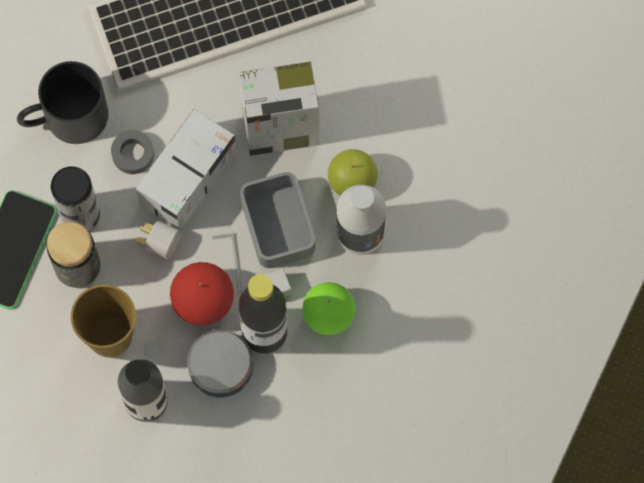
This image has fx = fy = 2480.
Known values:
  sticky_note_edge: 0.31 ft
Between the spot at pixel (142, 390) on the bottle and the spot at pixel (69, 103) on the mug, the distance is 1.5 ft.
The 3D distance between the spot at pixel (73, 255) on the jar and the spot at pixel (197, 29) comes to 1.3 ft.
